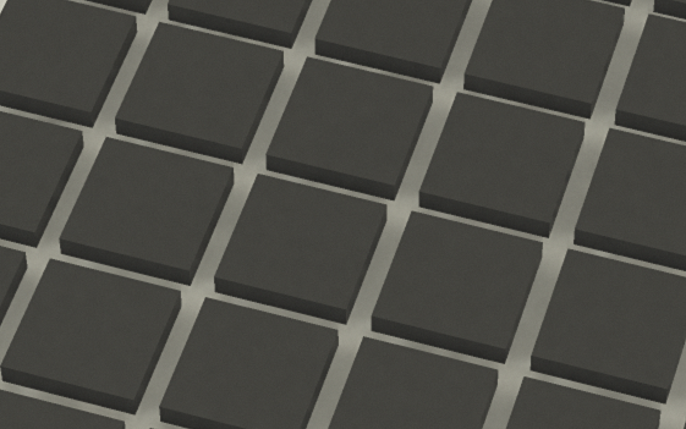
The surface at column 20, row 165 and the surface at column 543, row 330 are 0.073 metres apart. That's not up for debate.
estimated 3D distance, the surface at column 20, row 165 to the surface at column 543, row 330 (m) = 0.073
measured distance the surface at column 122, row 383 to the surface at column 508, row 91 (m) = 0.069
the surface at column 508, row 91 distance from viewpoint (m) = 0.46
